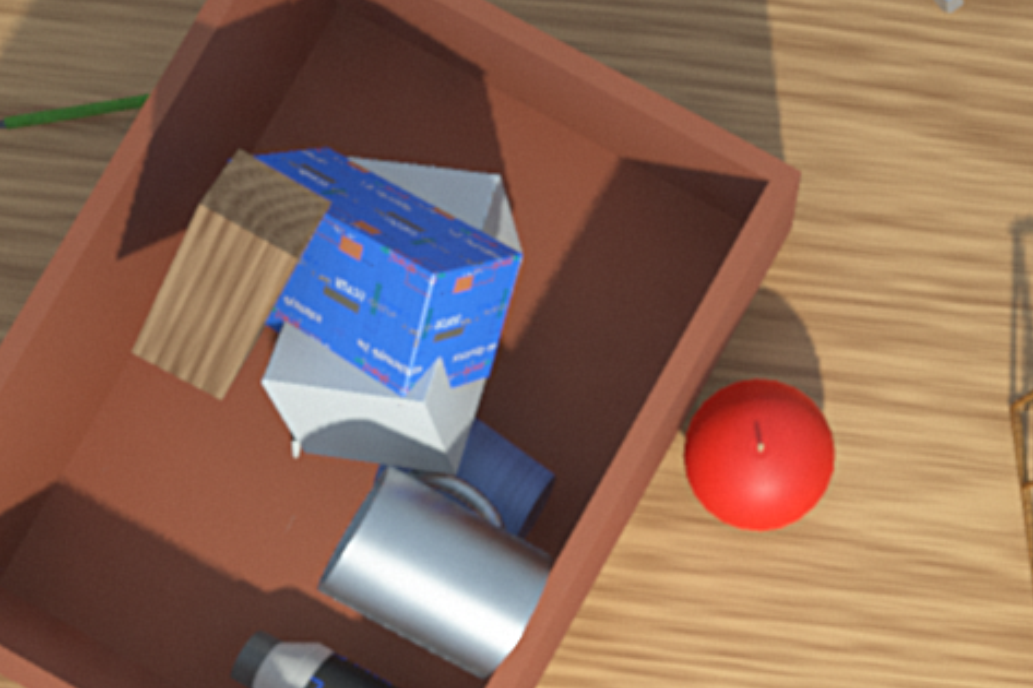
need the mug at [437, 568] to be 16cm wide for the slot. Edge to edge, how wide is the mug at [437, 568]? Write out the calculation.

Depth ≈ 74.3 cm
Edge pixels: (355, 516), (532, 611)
Size in the image = √((532 - 355)² + (611 - 516)²) = 201 px
Focal length ≈ 1600 px
Real size = depth · size in the image / focal length = 74.3 · 201 / 1600 = 9.3 cm
